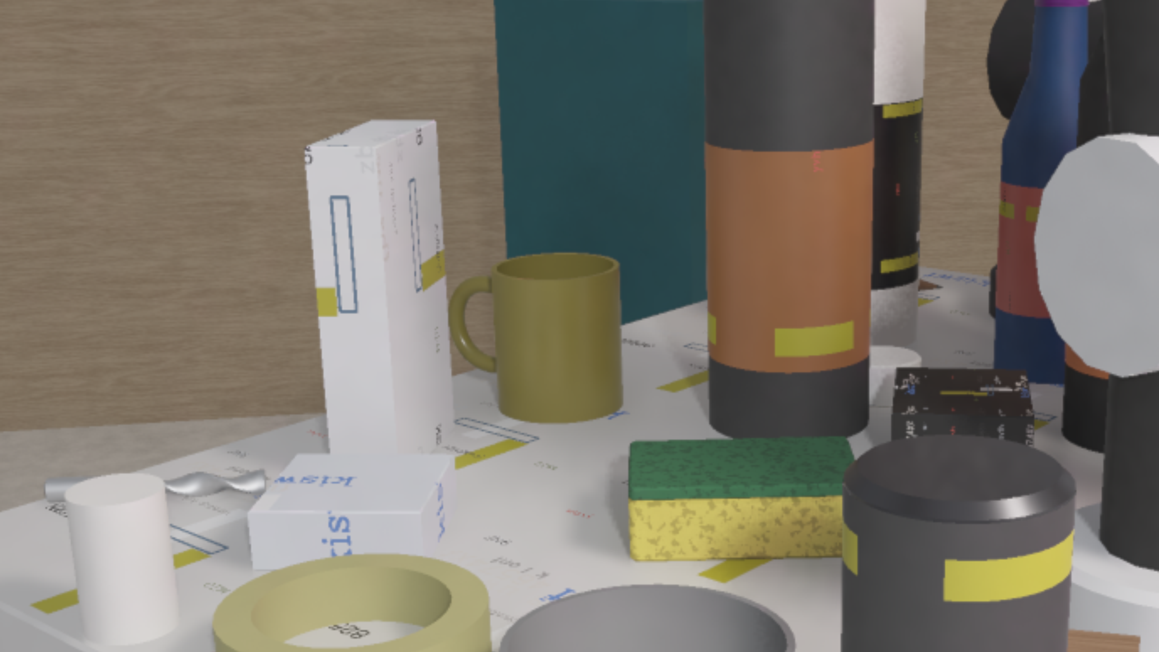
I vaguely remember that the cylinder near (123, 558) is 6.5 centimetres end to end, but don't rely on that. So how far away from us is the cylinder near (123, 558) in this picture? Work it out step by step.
True span ≈ 6.7 cm
Edge pixels: (112, 476), (134, 643)
Span in pixels = √((134 - 112)² + (643 - 476)²) = 168 px
Focal length ≈ 1680 px
Distance = focal length × true span / span in pixels = 1680 × 6.7 / 168 = 67.0 cm
